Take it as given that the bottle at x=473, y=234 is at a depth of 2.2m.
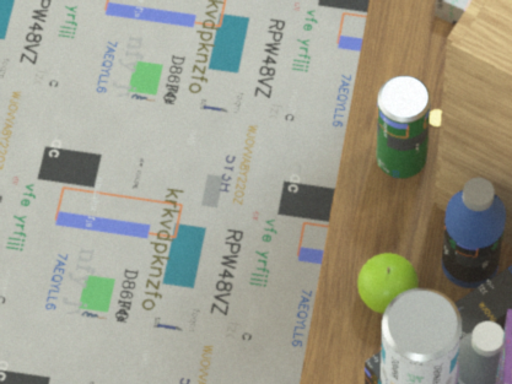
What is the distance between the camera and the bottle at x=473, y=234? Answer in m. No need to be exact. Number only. 2.2
